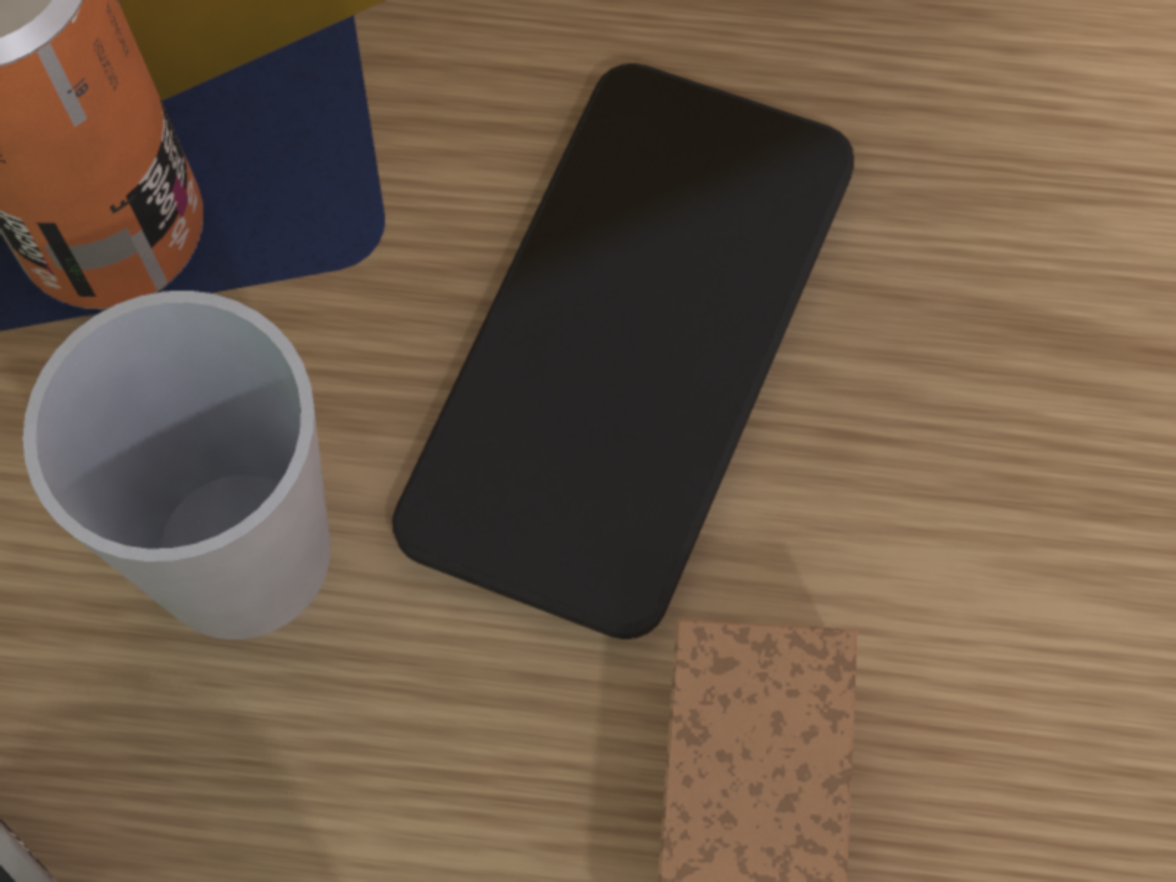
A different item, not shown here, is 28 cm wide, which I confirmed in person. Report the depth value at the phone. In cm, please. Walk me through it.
Physical size ~ 7.6 cm
Endpoints: (498, 291), (755, 401)
Apparent size = sqrt((755 - 498)**2 + (401 - 291)**2) = 280 px
Focal length ~ 2520 px
Distance = focal length * physical size / apparent size = 2520 * 7.6 / 280 = 68.4 cm
